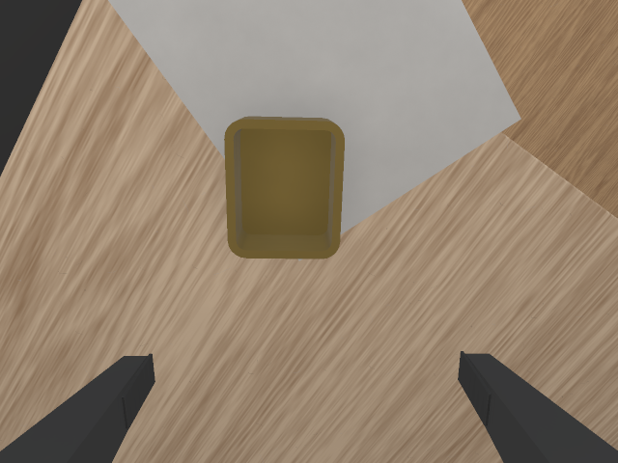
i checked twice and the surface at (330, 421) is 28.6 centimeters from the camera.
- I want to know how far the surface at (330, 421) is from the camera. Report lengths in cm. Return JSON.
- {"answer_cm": 28.6}
